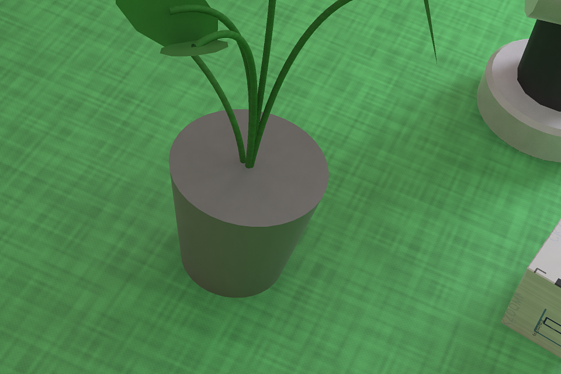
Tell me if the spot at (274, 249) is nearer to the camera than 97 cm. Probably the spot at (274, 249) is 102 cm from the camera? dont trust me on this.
yep
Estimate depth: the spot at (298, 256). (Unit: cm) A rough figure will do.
81 cm
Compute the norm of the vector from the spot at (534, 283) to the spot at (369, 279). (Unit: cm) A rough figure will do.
12 cm
